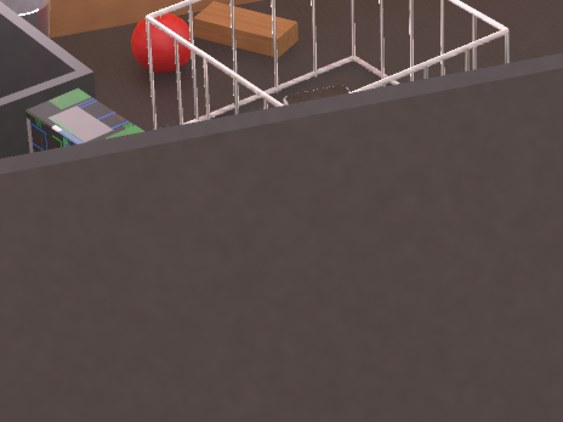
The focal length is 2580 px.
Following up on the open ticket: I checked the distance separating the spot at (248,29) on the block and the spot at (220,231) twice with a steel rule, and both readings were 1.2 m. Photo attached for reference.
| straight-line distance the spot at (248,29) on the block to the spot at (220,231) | 1.2 m. |
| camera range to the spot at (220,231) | 2.44 m. |
